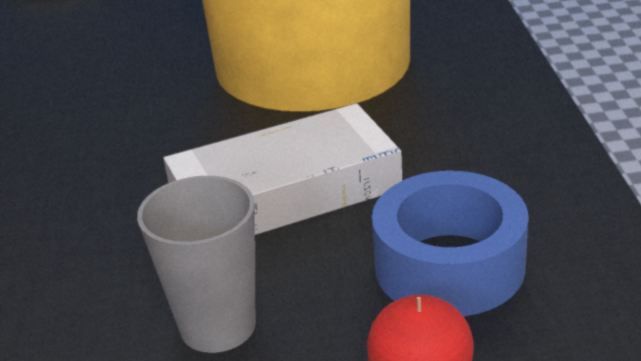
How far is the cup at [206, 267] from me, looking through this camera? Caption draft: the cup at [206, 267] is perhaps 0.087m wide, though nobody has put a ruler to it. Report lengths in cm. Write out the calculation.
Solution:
Real size ≈ 6.4 cm
Endpoints: (154, 264), (253, 263)
Size in pixels = √((253 − 154)² + (264 − 263)²) = 99 px
Focal length ≈ 1030 px
Distance from the camera = focal length × real size ÷ size in pixels = 1030 × 6.4 ÷ 99 = 66.6 cm
